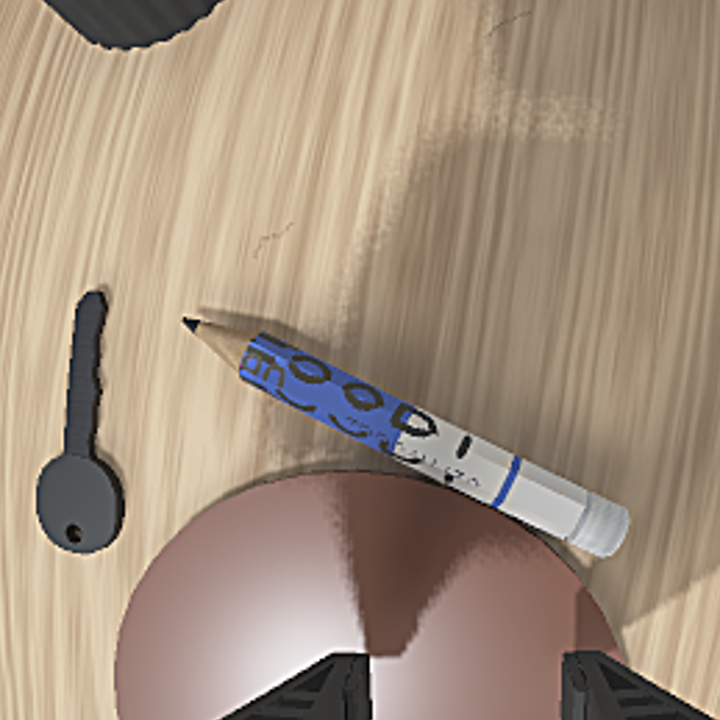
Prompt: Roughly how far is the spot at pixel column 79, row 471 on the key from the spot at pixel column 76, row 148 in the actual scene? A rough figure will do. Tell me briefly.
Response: Roughly 7 cm in a straight line.

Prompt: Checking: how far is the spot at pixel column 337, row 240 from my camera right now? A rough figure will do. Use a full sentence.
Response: The camera is 13 cm from the spot at pixel column 337, row 240.

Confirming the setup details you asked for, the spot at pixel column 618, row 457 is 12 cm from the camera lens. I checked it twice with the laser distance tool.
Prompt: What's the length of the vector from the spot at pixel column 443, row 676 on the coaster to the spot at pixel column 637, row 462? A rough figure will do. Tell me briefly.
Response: Straight line: 5 cm.

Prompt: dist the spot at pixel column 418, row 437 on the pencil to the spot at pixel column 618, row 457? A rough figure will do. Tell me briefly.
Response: It comes to 4 cm.

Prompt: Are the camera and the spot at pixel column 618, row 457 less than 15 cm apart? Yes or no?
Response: yes

